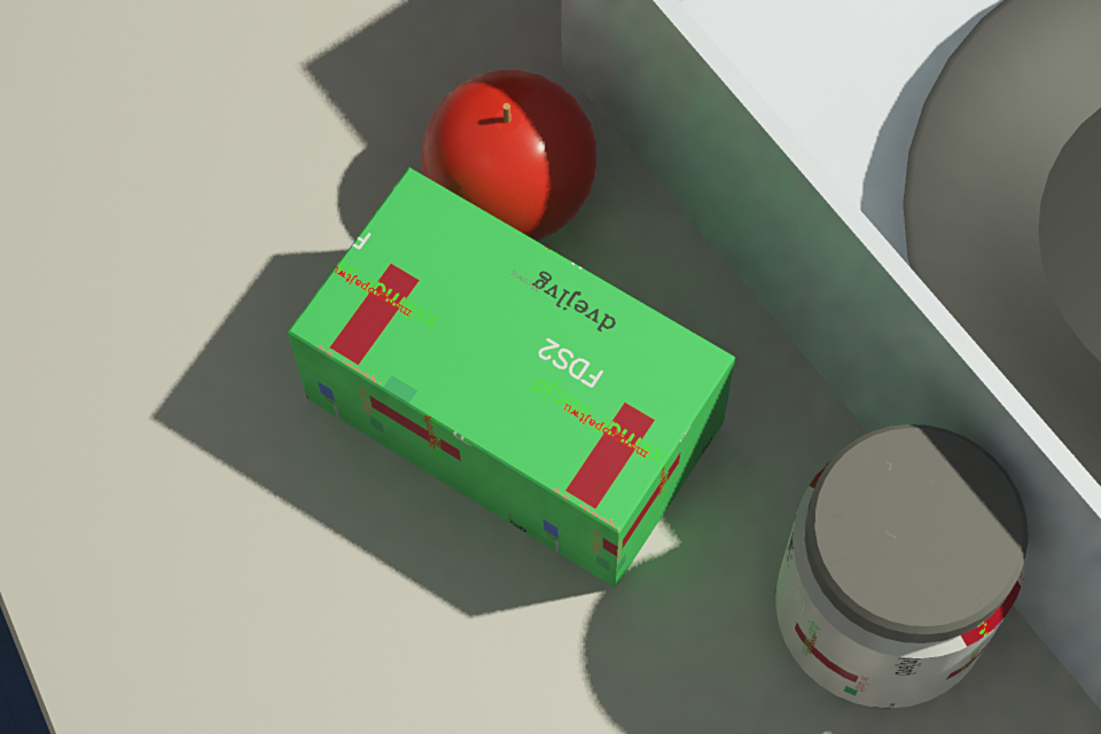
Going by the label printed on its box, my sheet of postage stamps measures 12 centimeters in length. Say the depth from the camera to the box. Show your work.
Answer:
Physical span ≈ 14.2 cm
Opposite edges: (336, 265), (685, 479)
Span in pixels = √((685 - 336)² + (479 - 265)²) = 409 px
Focal length ≈ 2300 px
Distance from the camera = focal length · physical span / span in pixels = 2300 · 14.2 / 409 = 79.9 cm
